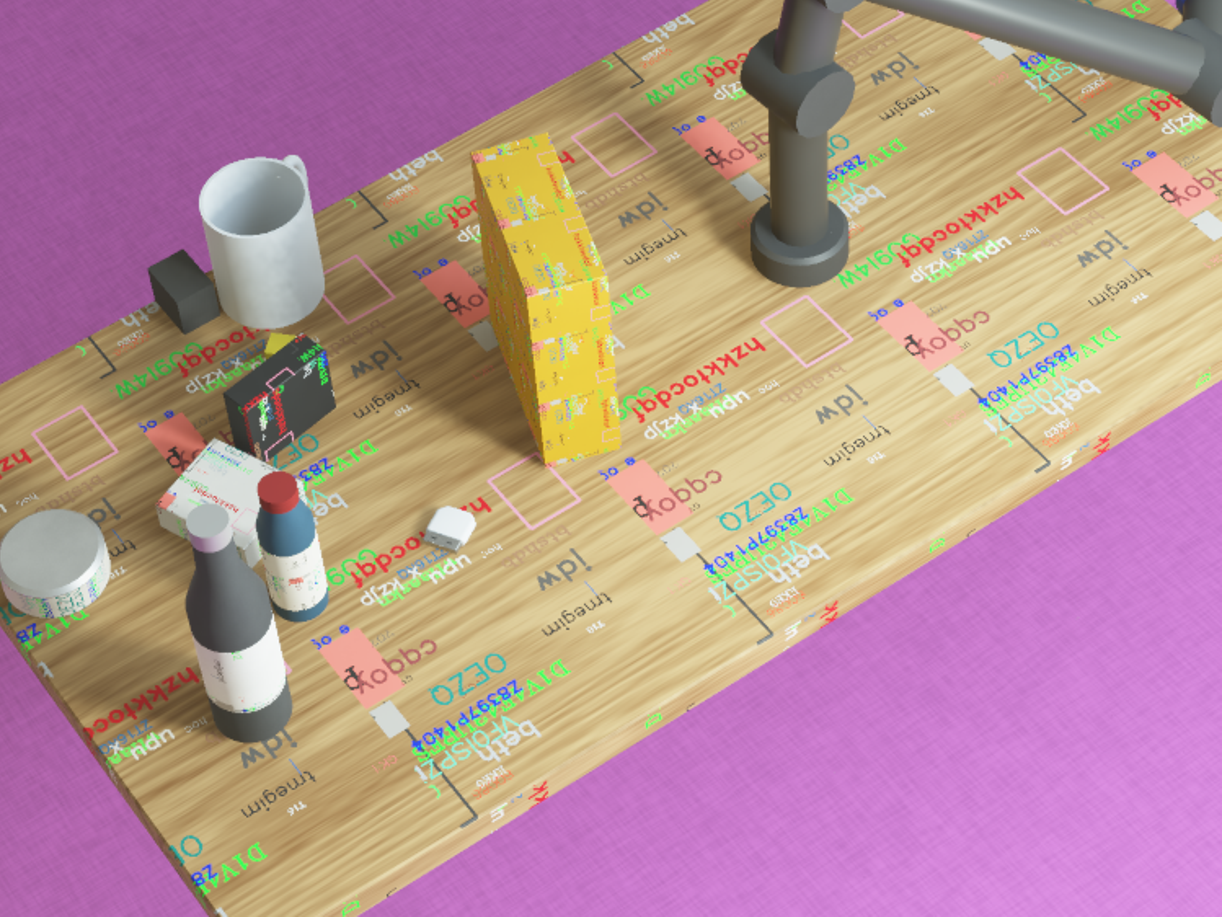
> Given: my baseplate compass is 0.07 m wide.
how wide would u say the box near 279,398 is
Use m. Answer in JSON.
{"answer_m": 0.09}
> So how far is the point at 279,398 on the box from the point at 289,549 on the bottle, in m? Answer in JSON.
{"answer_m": 0.18}
